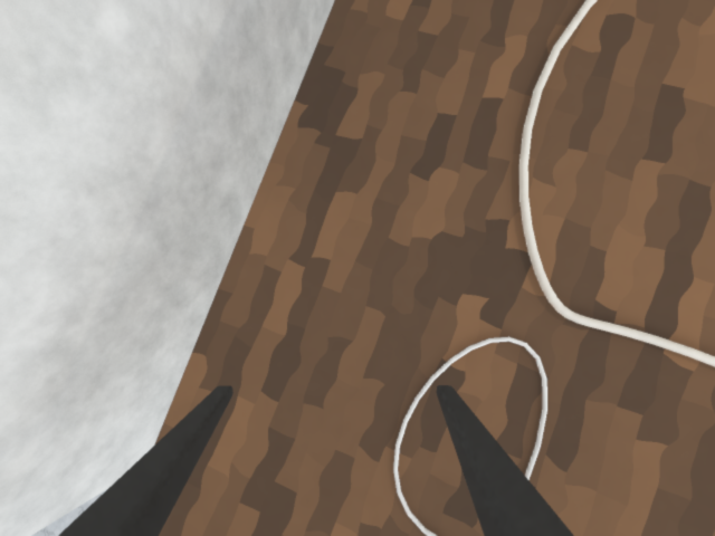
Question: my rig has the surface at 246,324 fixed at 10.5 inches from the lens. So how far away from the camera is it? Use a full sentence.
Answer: Seen from the camera, the surface at 246,324 lies at a depth of 10.5 inches.

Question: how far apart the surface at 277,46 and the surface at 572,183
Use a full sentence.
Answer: Taking depth into account, the surface at 277,46 and the surface at 572,183 are 27 inches apart.

